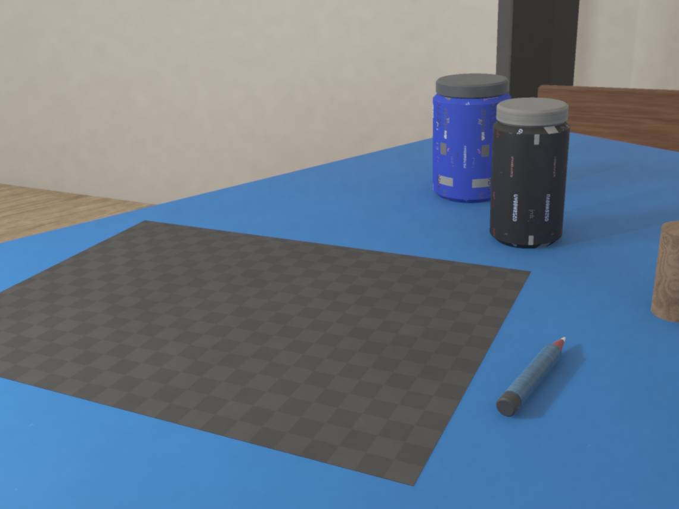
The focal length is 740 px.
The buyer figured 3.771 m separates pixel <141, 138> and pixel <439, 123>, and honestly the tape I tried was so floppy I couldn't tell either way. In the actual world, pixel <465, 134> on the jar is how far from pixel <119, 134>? approximately 3.239 m
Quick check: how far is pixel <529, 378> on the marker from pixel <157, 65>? approximately 3.305 m
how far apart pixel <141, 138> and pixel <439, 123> approximately 3.11 m
